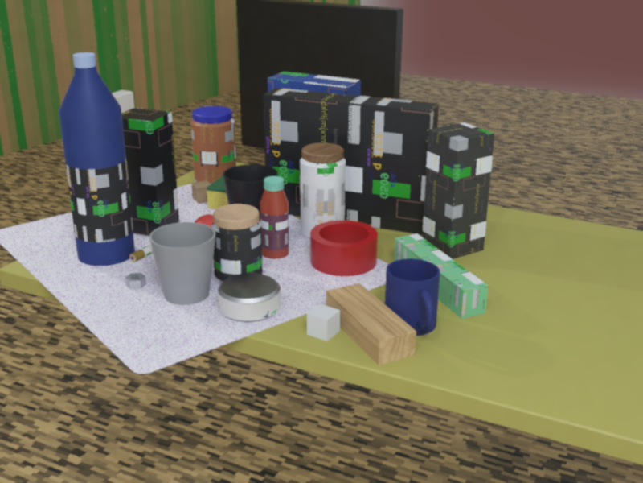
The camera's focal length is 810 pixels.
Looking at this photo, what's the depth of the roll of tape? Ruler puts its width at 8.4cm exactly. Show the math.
Actual span = 8.4 cm (your figure)
Edges: (310, 248), (377, 248)
Span in the image = 377 - 310 = 67 px
Distance from the camera = focal length · actual span / span in the image = 810 · 8.4 / 67 = 101.6 cm
